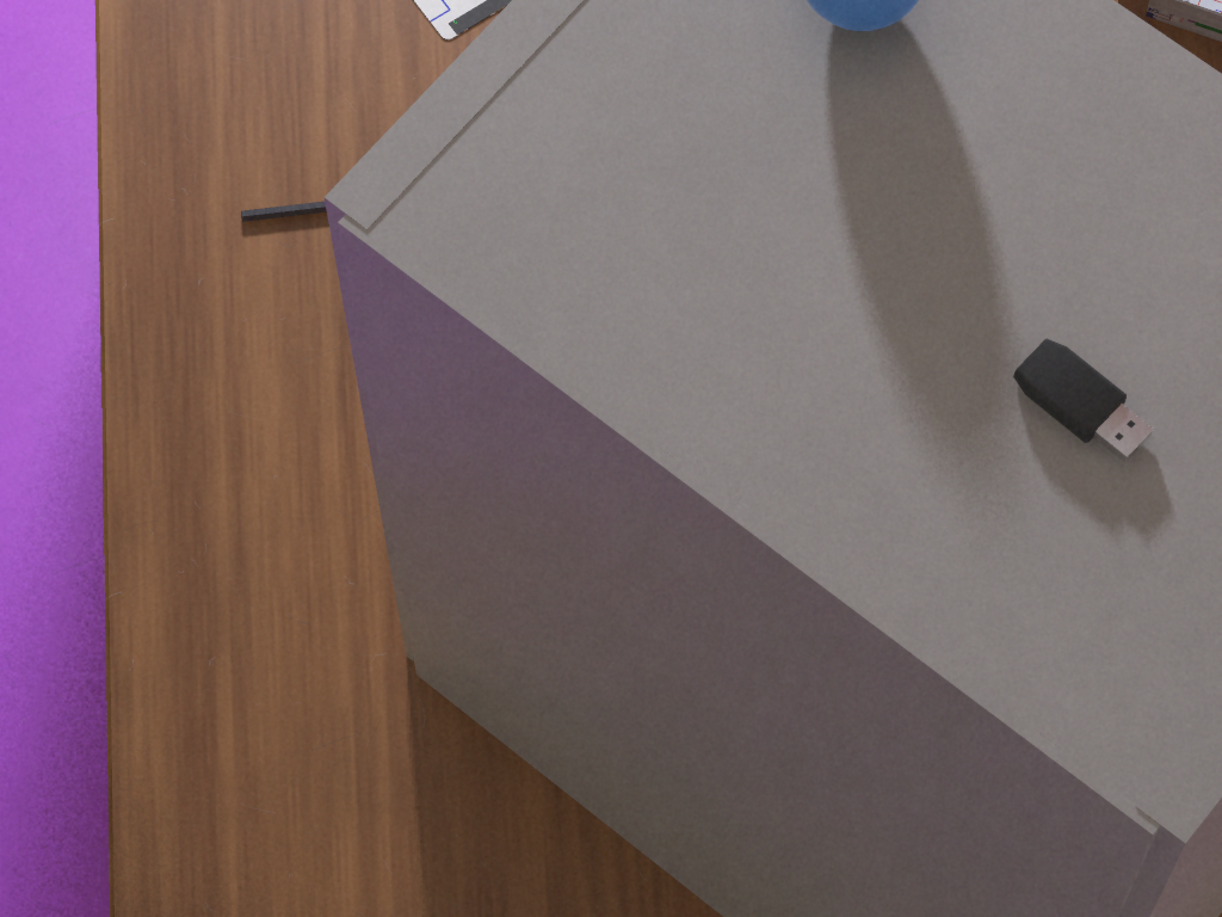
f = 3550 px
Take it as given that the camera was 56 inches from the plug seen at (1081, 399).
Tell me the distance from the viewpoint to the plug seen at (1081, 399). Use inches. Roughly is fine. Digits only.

56

